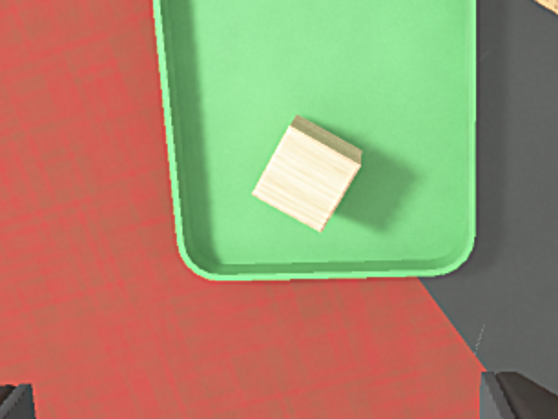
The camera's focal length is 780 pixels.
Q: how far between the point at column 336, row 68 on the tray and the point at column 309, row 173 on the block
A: 0.05 m
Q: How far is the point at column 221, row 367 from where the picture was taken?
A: 0.367 m
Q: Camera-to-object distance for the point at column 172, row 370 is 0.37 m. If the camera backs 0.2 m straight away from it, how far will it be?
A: 0.57 m
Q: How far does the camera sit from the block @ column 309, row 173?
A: 0.301 m
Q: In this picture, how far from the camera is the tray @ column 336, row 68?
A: 0.319 m
